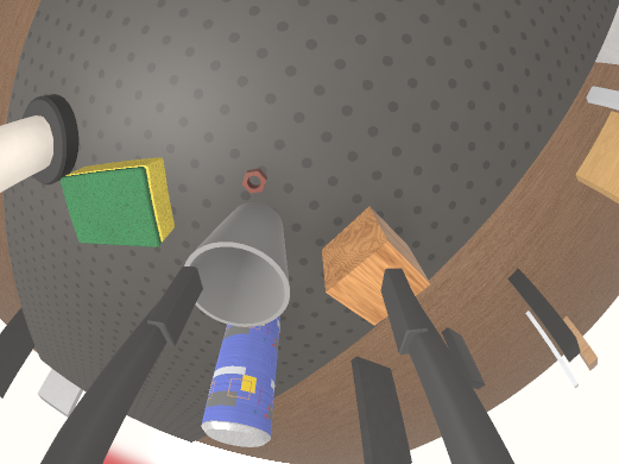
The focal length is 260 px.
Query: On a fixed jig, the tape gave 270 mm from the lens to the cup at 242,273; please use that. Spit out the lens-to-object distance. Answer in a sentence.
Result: The cup at 242,273 sits 270 mm from the camera.
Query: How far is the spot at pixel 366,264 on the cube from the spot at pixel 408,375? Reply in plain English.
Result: Straight-line distance, the spot at pixel 366,264 on the cube to the spot at pixel 408,375: 3066 mm.
